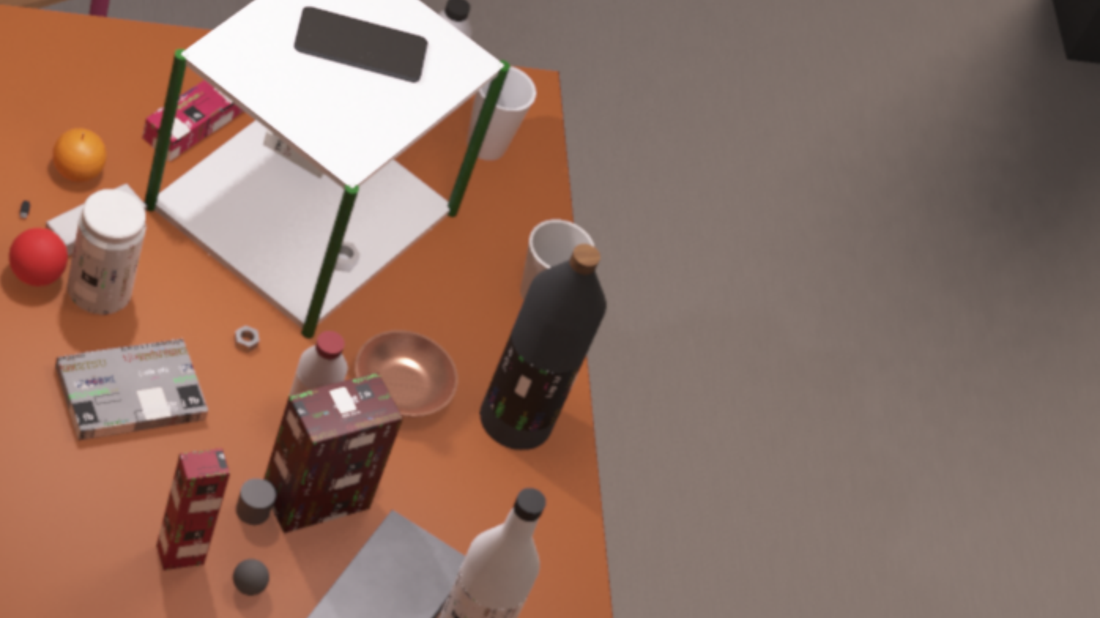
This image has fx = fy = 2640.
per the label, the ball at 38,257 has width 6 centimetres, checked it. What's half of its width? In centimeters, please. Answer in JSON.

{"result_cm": 3}

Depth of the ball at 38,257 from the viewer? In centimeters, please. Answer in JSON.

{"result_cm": 275}

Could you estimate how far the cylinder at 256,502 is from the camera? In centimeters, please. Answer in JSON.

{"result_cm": 267}

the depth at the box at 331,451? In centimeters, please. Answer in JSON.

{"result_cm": 259}

